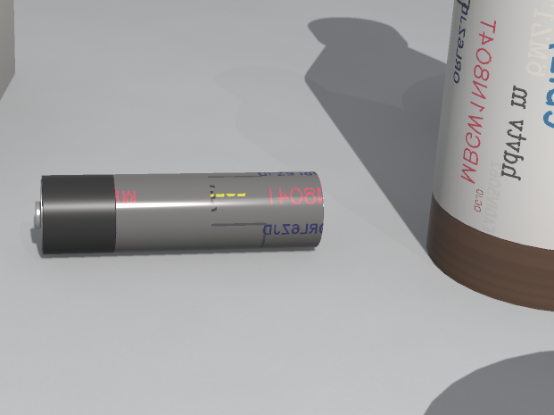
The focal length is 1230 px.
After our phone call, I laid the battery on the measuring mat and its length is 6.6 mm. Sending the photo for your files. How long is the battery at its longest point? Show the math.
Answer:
6.6 mm can't be right, so I'll go by the picture.
Depth ≈ 28.5 cm
Edges: (35, 214), (323, 210)
Span in the image = √((323 − 35)² + (214 − 210)²) = 288 px
Actual span = depth × span in the image ÷ focal length = 28.5 × 288 ÷ 1230 = 6.7 cm
